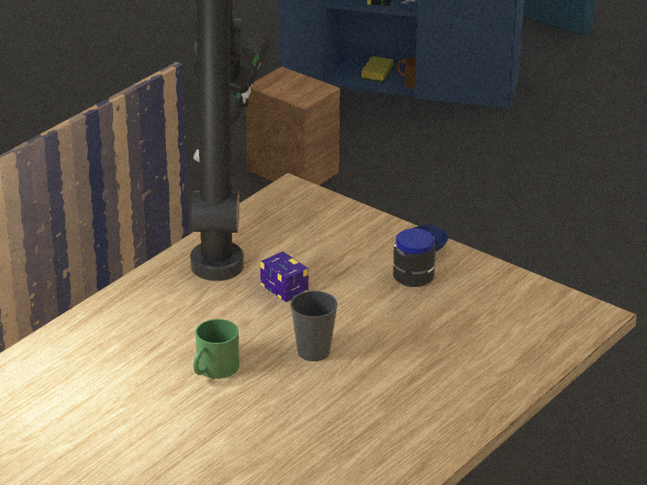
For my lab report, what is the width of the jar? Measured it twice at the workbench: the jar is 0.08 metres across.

0.08 metres.

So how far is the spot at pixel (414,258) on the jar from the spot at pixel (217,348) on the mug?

0.48 metres.

